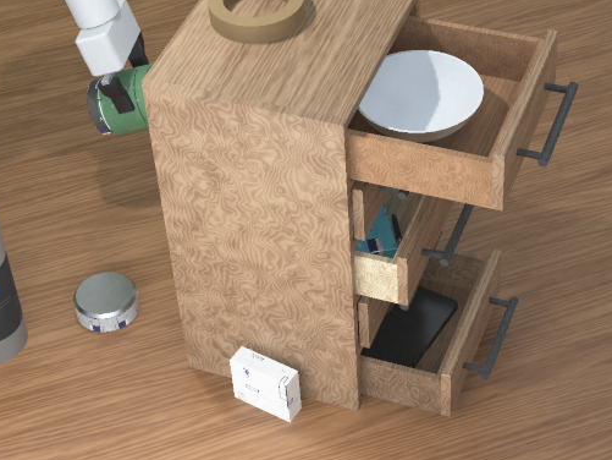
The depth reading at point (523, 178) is 2.2 m.
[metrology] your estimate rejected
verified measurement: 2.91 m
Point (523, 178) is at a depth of 2.91 m.
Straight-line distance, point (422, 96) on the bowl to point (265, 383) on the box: 0.54 m.
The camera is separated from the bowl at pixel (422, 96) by 2.31 m.
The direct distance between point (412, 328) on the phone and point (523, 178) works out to 0.46 m.
